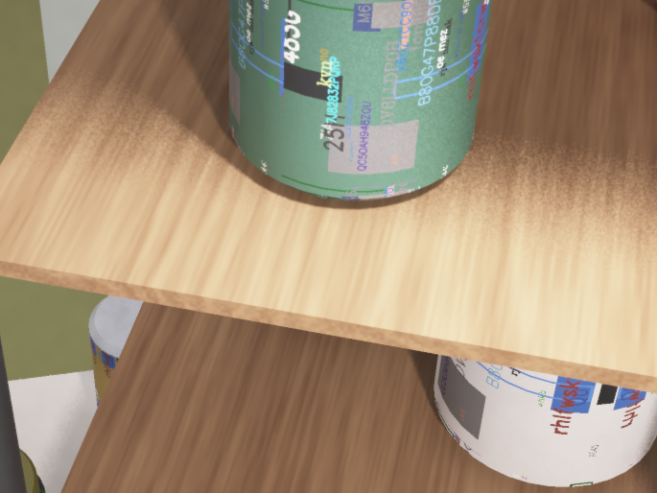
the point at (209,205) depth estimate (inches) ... 15.4
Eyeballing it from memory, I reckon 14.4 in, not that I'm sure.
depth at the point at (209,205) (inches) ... 15.4
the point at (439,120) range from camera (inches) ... 14.9
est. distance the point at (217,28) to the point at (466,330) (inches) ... 6
